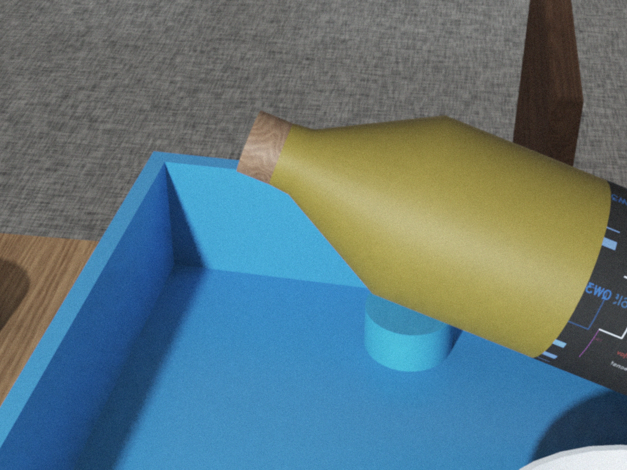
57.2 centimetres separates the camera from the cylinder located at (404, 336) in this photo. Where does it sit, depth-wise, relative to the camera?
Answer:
57.2 centimetres.
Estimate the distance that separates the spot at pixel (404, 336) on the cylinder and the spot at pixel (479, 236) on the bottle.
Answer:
Approximately 12.2 centimetres.
